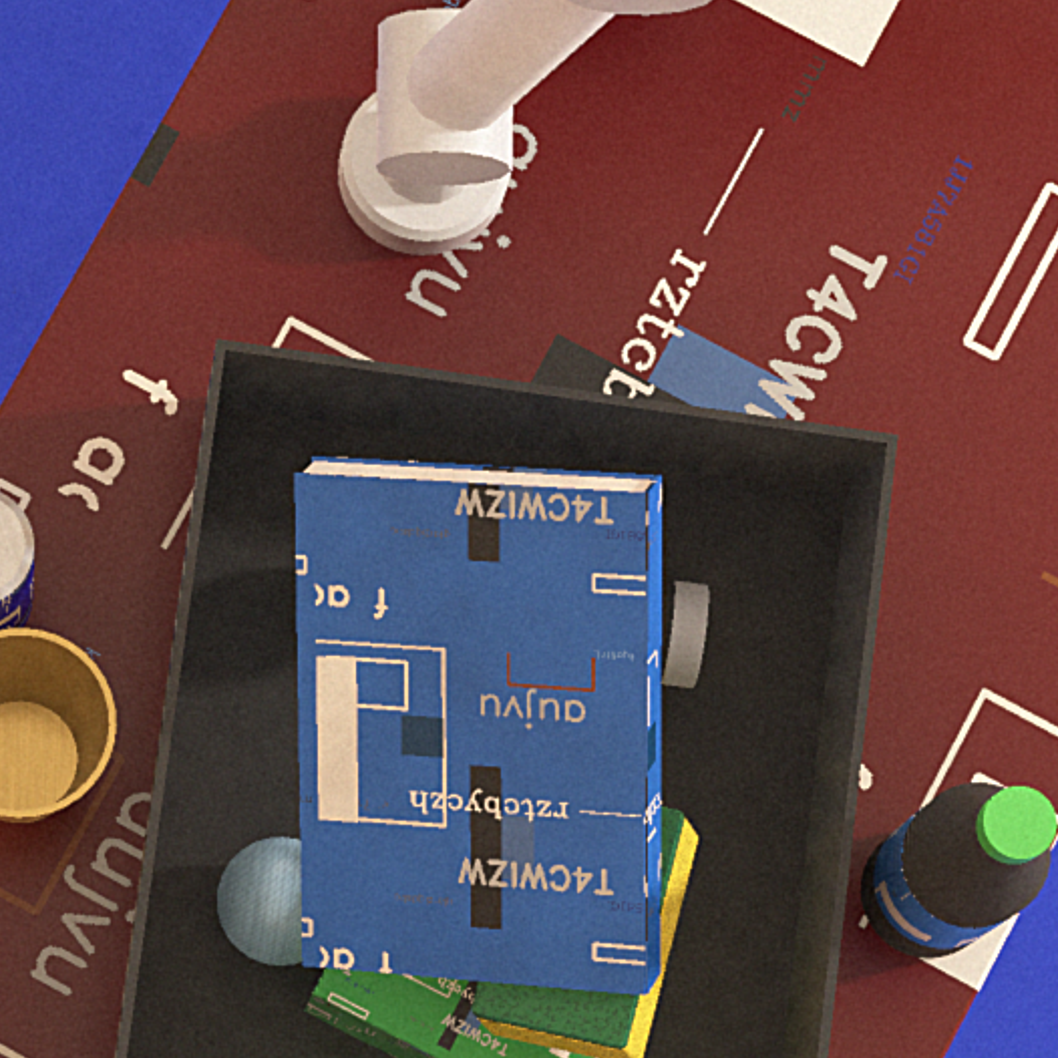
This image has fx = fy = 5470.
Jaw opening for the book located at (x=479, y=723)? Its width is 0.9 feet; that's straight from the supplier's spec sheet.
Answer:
0.9 feet
